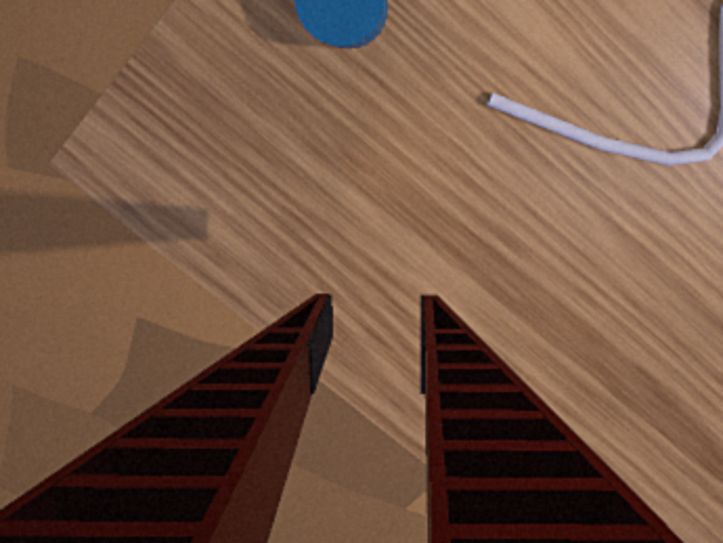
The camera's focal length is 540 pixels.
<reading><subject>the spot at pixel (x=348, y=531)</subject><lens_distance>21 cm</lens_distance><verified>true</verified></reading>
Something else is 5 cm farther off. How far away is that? 26 cm
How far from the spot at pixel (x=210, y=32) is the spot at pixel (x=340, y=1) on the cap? 4.5 cm
